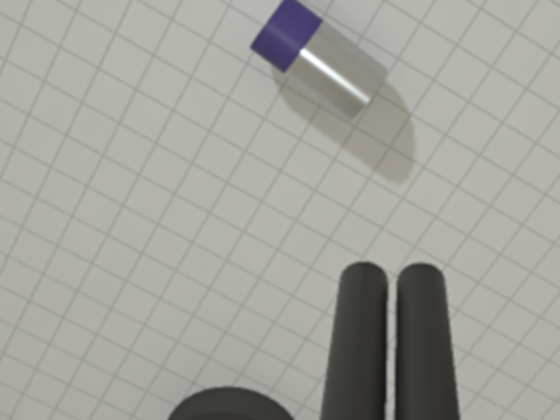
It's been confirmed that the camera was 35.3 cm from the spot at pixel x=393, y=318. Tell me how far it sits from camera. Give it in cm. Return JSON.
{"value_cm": 35.3}

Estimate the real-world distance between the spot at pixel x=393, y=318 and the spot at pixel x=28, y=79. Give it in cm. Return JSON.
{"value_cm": 19.5}

